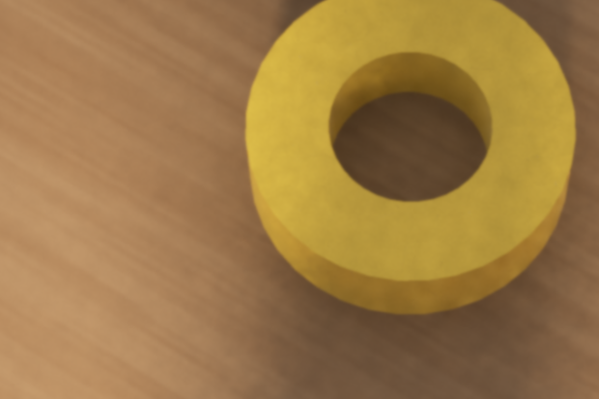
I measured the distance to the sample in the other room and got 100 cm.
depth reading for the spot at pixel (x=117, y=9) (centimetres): 53.4
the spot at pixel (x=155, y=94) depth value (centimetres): 52.6
